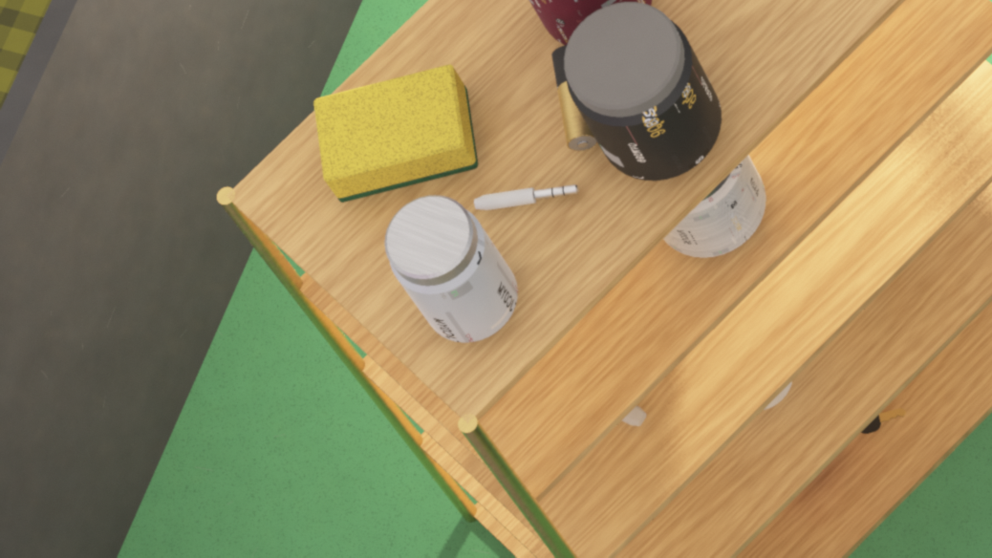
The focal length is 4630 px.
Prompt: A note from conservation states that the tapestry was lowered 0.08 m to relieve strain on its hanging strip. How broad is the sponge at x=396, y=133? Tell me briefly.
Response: The sponge at x=396, y=133: about 0.07 m.

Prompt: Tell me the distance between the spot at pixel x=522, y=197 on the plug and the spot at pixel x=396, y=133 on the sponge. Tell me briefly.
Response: approx 0.1 m

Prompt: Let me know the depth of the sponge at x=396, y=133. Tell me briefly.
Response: It's 3.07 m away.

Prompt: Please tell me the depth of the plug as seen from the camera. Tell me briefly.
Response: Approximately 3.05 m.

